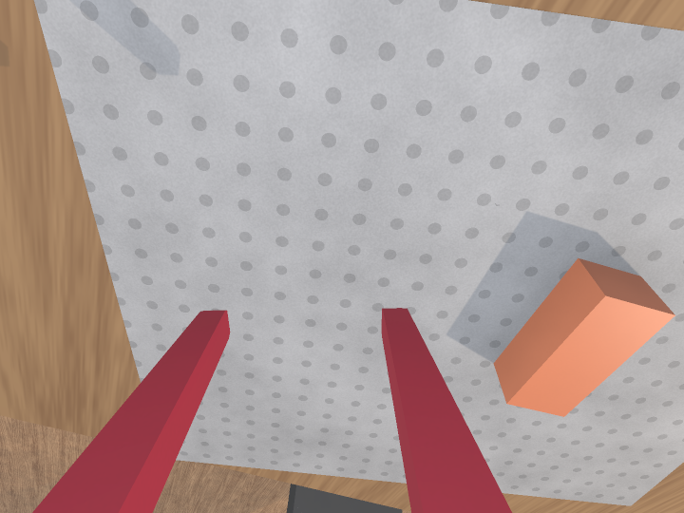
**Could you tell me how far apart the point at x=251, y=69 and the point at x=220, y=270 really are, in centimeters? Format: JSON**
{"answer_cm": 8.1}

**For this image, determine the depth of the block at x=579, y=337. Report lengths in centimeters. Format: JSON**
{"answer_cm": 15.3}

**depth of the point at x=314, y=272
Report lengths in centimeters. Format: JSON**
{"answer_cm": 16.8}

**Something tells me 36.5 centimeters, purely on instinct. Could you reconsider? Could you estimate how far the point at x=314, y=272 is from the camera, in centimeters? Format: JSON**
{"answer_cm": 16.8}

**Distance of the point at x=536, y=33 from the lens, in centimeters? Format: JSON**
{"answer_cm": 11.5}

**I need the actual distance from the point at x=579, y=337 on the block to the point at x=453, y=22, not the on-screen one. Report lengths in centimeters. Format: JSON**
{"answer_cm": 11.9}

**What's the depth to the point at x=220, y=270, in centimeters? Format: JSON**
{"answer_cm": 17}

